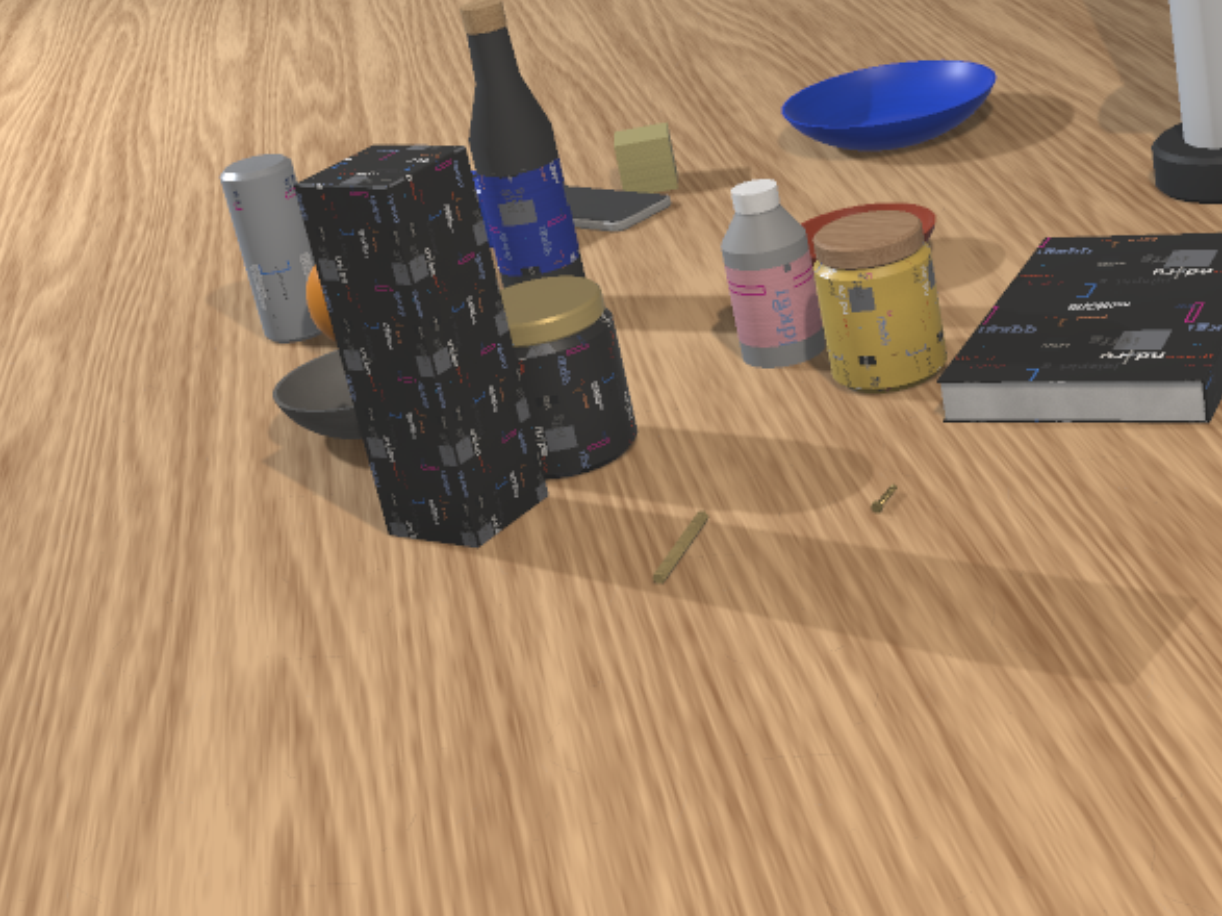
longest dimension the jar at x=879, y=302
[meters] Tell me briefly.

close to 0.11 m

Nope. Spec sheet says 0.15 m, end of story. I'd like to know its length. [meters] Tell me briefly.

No need to estimate: it's 0.15 m.

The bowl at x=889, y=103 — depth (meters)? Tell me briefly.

2.63 m from the camera.

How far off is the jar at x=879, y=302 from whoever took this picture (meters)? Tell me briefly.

It's 1.84 m away.

